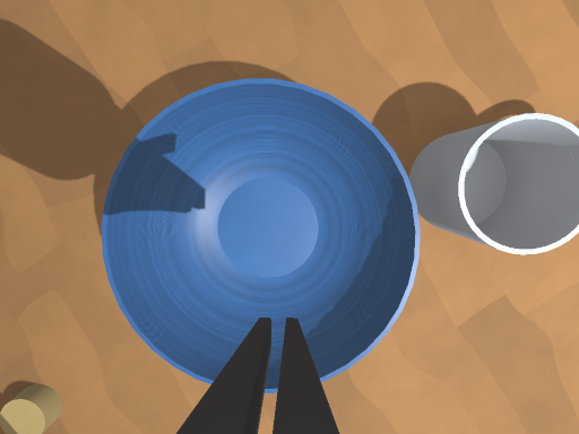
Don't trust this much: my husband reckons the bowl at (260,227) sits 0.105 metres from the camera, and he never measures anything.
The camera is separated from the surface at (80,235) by 0.299 metres.
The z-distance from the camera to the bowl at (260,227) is 0.291 metres.
